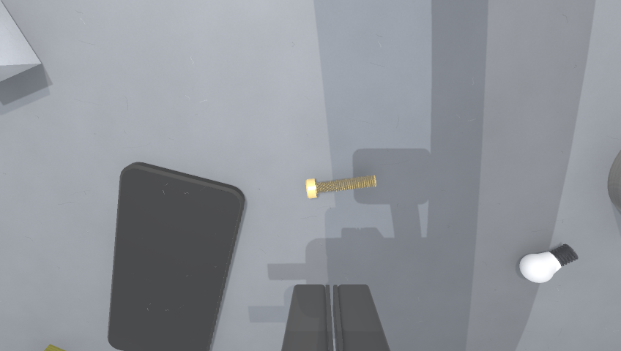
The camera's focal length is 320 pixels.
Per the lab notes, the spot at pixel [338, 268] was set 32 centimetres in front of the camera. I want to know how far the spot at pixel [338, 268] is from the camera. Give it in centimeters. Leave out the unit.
32
